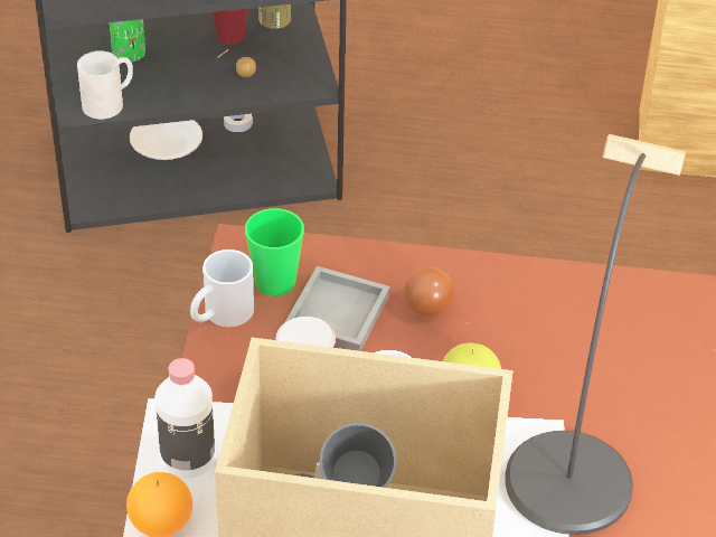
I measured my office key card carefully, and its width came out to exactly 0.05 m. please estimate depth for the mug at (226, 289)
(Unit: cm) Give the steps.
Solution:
Actual size ≈ 6.5 cm
Opposite edges: (204, 288), (253, 288)
Apparent size = 253 - 204 = 49 px
Focal length ≈ 1740 px
Distance = focal length * actual size / apparent size = 1740 * 6.5 / 49 = 230.8 cm
